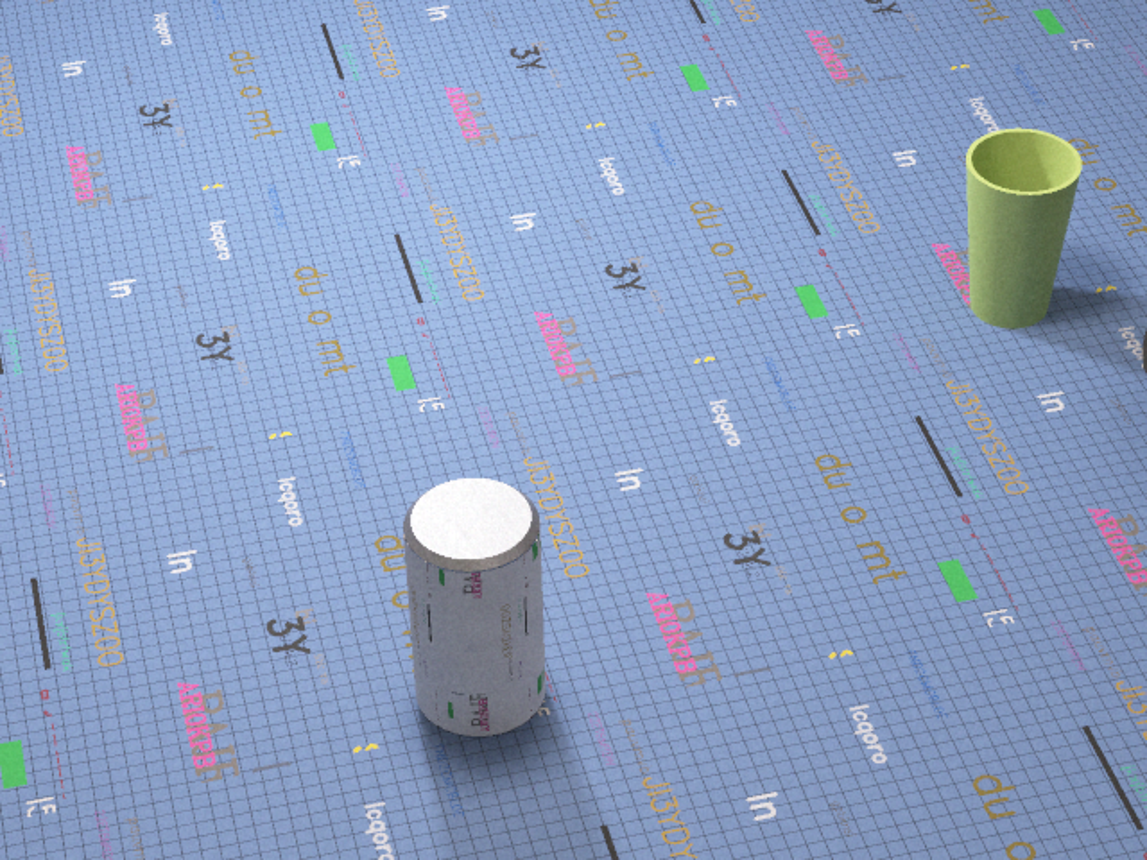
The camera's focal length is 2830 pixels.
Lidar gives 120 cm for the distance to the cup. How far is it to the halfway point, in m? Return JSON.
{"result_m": 0.6}
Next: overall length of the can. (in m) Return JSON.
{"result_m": 0.1}
